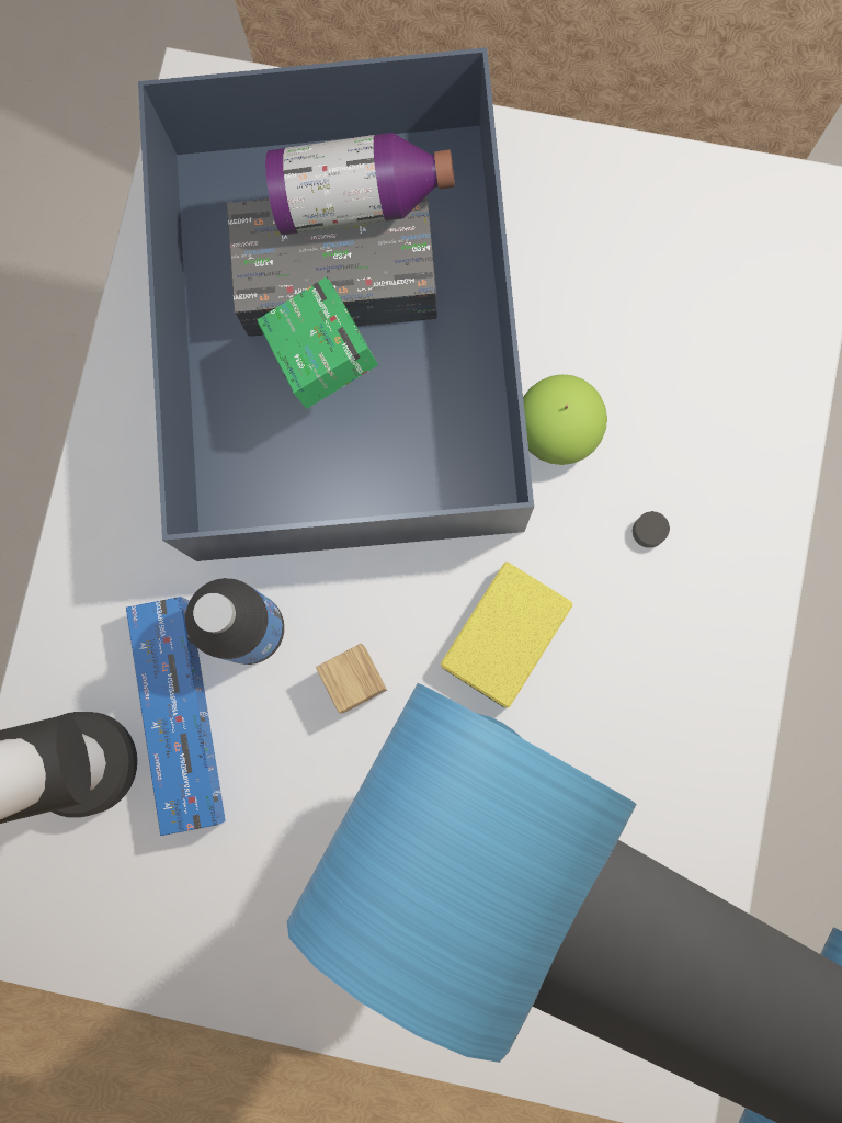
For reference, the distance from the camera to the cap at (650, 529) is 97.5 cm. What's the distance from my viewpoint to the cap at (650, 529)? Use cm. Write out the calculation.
Distance from the camera = 97.5 cm (your figure)
So the depth is 97.5 cm.
